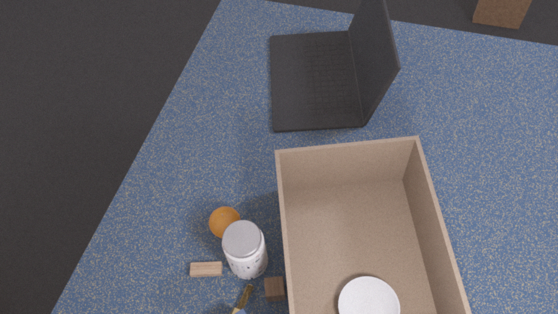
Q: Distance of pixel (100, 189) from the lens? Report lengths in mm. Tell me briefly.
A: That's 2106 mm.
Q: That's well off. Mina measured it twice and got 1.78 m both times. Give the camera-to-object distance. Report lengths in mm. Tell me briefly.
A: 1780 mm from the camera.
